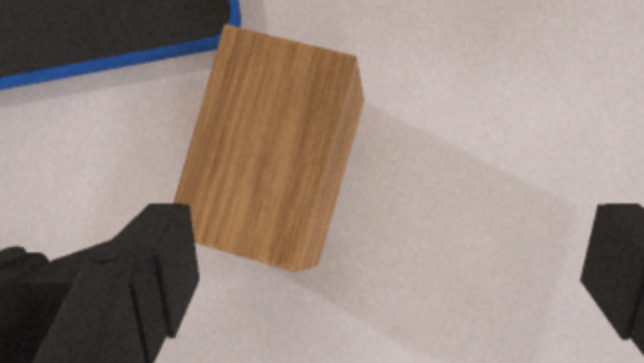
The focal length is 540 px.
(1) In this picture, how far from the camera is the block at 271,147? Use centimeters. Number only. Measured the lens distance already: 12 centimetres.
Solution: 12
